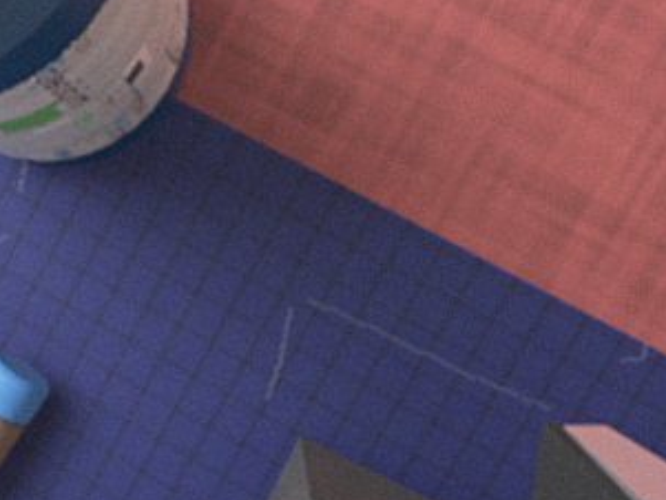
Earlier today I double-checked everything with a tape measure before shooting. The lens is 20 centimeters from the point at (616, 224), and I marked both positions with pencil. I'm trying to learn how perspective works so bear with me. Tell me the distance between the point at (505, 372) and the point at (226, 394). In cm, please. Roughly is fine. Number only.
6
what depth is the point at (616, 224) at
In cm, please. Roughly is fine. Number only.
20
